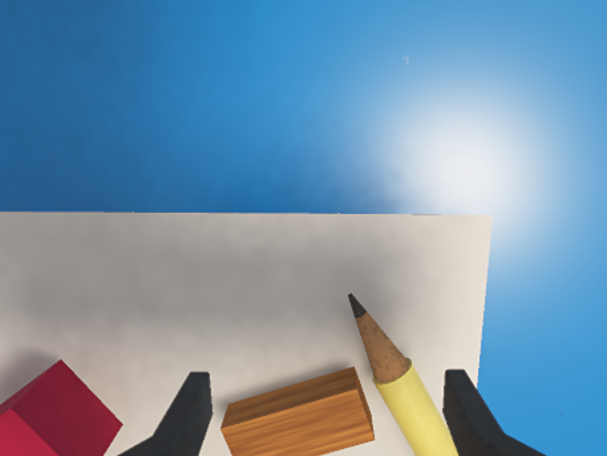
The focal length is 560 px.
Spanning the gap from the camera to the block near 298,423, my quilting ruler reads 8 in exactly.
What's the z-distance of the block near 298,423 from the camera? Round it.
8 in, as you mentioned.
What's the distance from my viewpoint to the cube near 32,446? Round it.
7 in.
